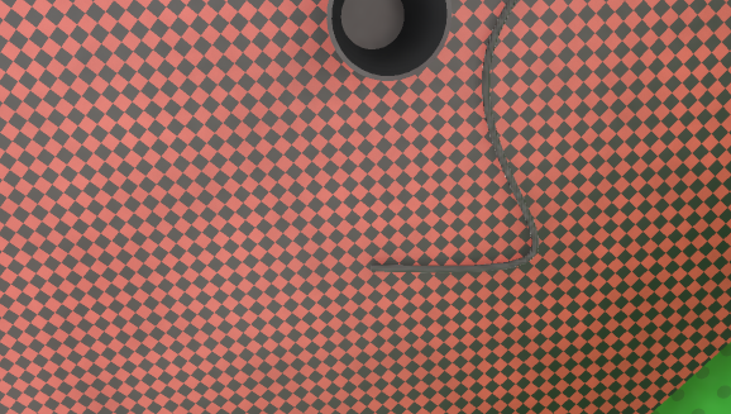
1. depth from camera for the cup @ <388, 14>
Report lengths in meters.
About 0.45m.
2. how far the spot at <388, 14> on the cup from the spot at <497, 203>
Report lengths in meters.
I get 0.174m.
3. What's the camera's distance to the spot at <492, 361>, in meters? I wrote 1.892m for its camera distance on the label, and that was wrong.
I'd estimate 0.552m.
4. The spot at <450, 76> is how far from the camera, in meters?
I'd estimate 0.472m.
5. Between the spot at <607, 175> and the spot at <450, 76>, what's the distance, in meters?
~0.156m
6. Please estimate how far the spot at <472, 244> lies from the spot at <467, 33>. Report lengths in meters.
That's roughly 0.17m.
